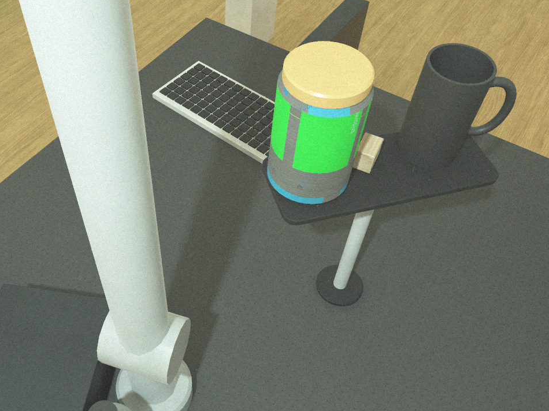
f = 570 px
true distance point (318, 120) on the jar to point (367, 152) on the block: 12.9 centimeters
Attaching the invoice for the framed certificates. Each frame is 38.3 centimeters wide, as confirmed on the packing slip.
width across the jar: 8.3 centimeters
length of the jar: 15.8 centimeters
